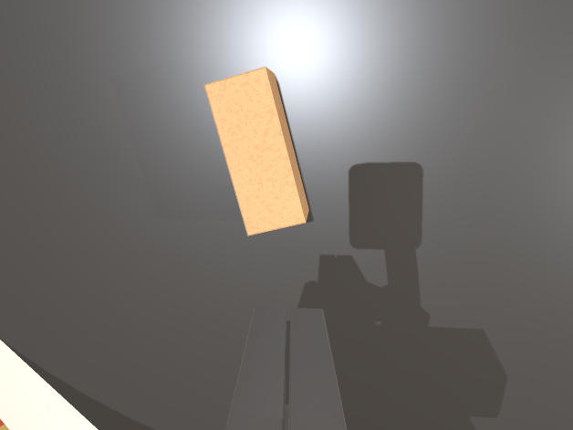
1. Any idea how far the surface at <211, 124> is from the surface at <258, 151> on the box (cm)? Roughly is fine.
5
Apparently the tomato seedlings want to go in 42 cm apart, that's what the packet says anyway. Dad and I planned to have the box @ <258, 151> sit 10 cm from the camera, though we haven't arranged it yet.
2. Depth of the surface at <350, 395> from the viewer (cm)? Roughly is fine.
25
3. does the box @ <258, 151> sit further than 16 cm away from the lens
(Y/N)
Y.
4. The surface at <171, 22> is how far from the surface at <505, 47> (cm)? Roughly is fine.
17
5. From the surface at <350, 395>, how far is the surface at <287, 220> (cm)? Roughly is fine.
13
